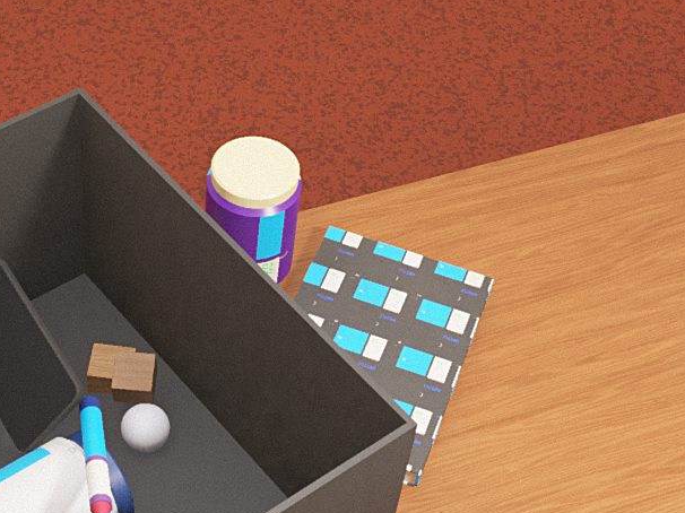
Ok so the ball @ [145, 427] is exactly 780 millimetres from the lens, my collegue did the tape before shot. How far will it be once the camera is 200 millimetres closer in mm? 580 millimetres
